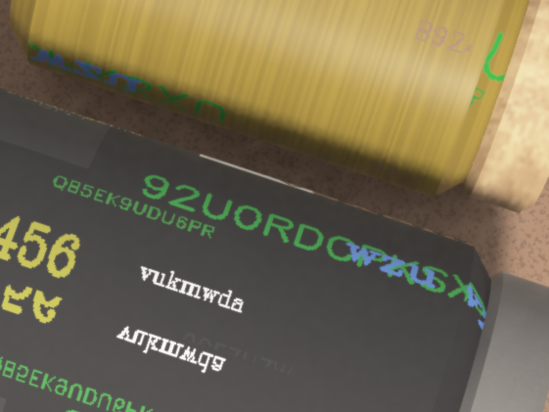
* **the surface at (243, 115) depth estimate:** 22.1 inches
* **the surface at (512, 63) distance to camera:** 21.5 inches
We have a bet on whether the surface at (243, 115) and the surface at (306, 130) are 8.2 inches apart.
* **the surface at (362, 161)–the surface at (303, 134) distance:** 0.5 inches
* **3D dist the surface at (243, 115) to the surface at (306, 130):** 0.5 inches
